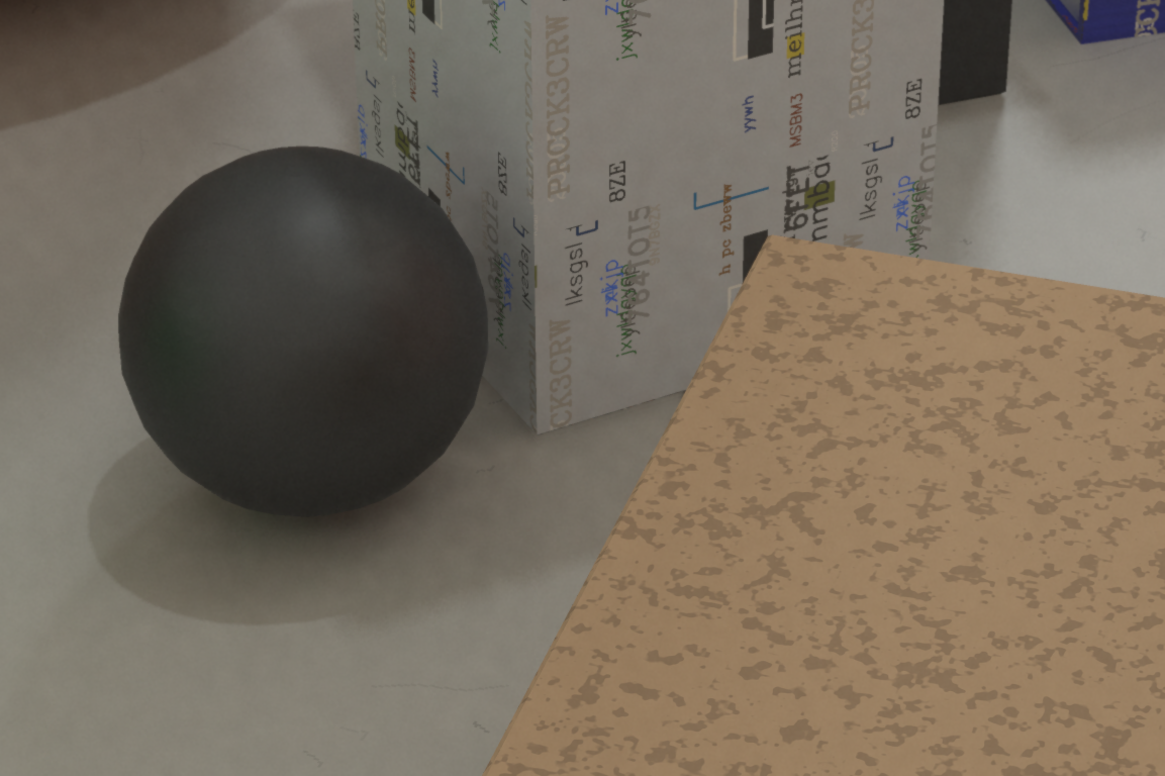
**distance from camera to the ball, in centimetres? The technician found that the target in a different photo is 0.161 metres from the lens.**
roughly 53.7 cm

